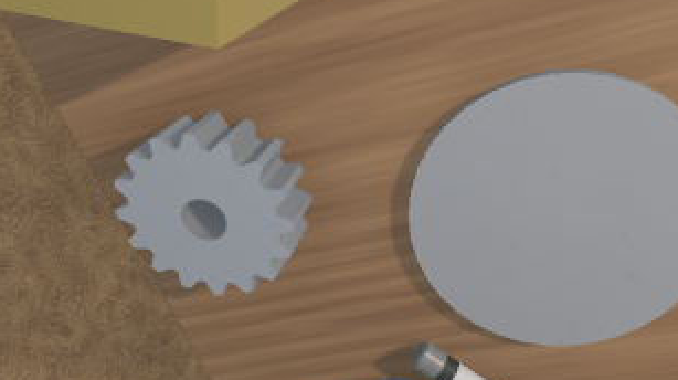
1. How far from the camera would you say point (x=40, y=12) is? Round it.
12 centimetres
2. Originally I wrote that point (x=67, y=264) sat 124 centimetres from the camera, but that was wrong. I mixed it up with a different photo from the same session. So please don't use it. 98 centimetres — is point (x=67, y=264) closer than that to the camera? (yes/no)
yes
